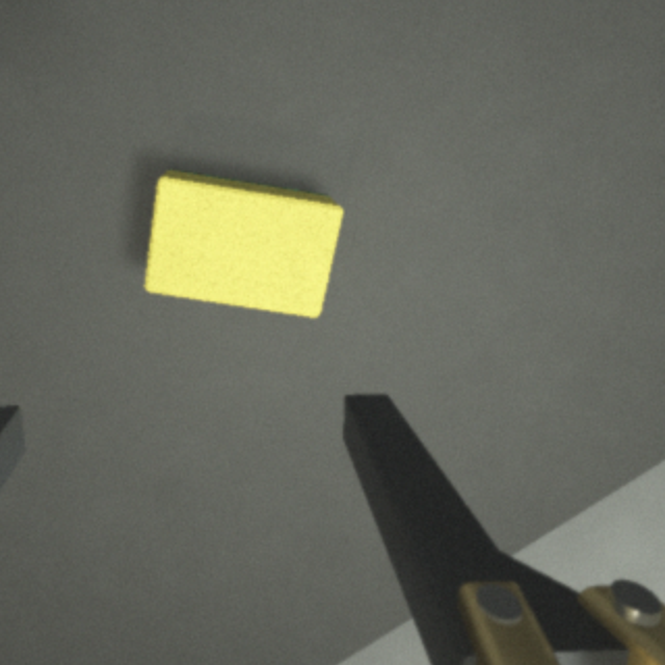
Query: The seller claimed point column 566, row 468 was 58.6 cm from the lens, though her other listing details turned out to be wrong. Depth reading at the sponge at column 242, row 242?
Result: around 29.4 cm
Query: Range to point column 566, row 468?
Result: around 45.3 cm
